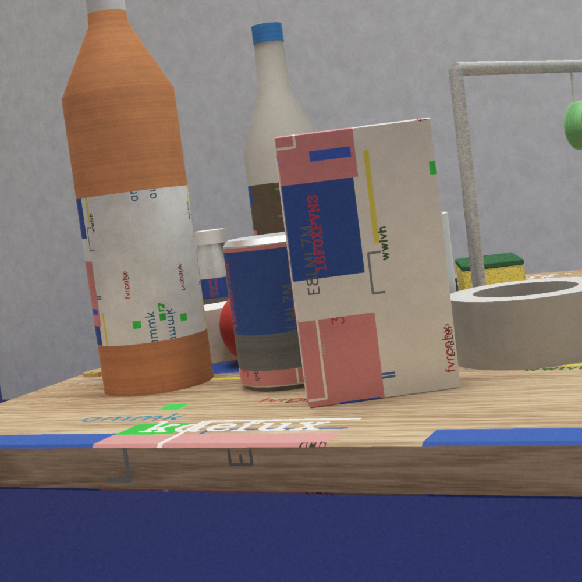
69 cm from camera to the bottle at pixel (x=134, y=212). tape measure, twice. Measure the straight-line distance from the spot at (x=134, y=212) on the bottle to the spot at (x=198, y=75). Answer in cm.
About 387.2 cm
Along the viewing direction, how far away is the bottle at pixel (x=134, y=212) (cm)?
69 cm
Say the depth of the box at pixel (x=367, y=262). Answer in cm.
About 58.6 cm
